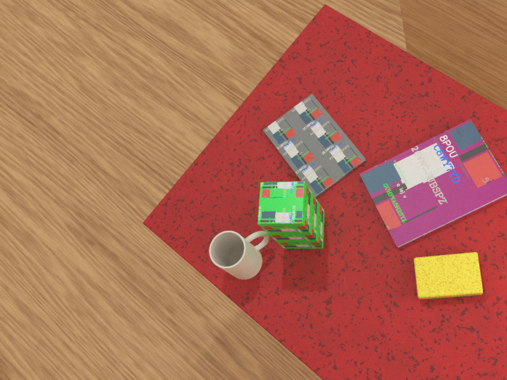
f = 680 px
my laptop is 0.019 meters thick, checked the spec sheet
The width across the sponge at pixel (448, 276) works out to 0.071 meters.
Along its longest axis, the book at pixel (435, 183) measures 0.225 meters.
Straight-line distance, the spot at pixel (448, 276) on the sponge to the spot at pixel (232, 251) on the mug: 0.397 meters.
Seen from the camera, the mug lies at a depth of 1.287 meters.
